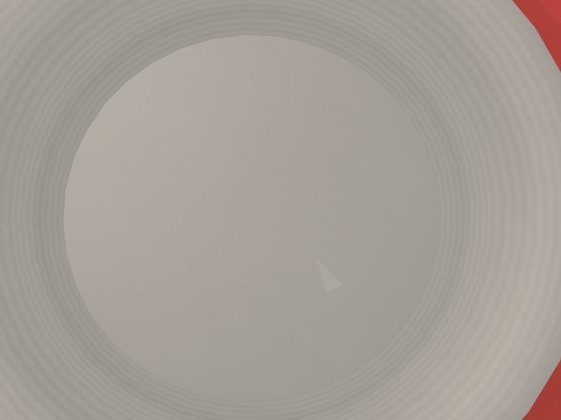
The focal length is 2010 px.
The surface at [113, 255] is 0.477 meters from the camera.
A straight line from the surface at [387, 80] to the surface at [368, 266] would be 0.046 meters long.
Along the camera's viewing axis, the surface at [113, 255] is 0.477 meters out.
